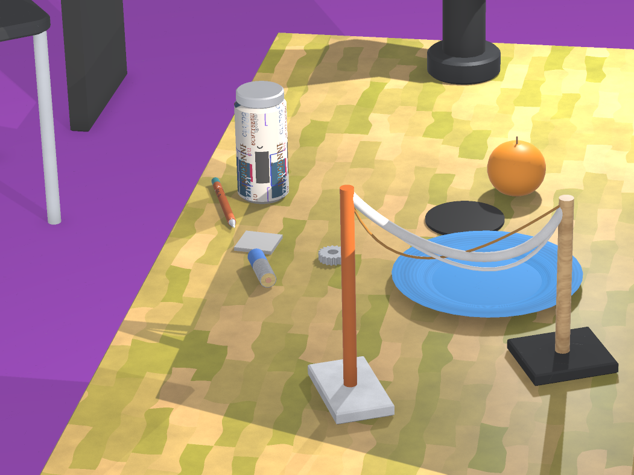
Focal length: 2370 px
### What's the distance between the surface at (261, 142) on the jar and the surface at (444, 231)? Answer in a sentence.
It comes to 1 foot.

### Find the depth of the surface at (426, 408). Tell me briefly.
Roughly 9 feet from the viewpoint.

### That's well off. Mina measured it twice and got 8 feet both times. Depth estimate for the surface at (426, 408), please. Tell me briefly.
8 feet.

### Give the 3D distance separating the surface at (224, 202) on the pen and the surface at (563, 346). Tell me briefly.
Straight line: 2 feet.

